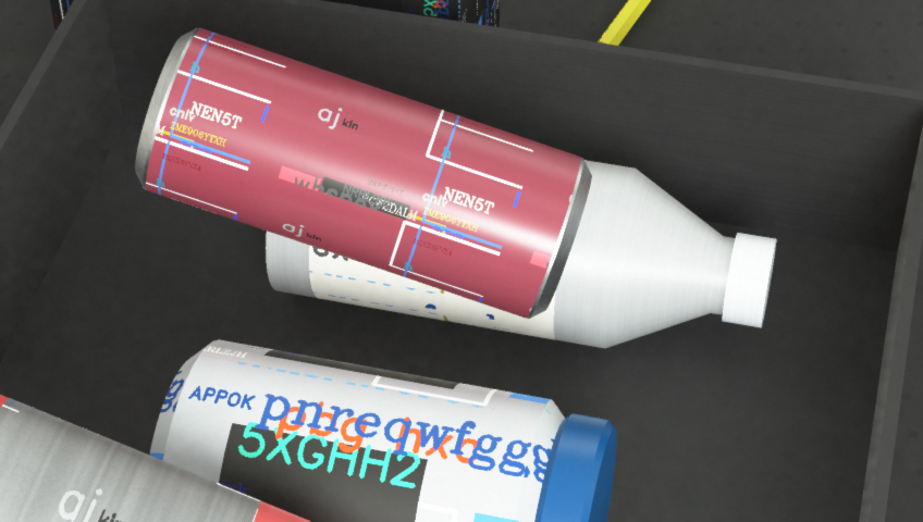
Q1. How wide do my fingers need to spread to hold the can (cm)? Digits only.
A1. 5.2

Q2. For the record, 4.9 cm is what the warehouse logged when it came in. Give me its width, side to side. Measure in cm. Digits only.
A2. 4.9

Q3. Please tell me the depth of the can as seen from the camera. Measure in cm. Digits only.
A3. 62.1

